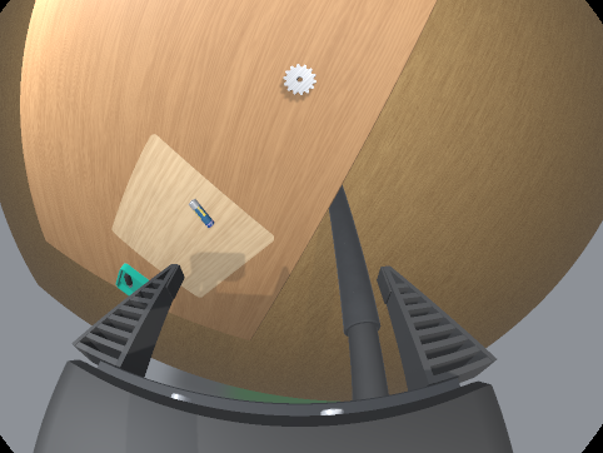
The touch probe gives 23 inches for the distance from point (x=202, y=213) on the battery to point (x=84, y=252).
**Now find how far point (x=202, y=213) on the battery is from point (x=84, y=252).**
23 inches

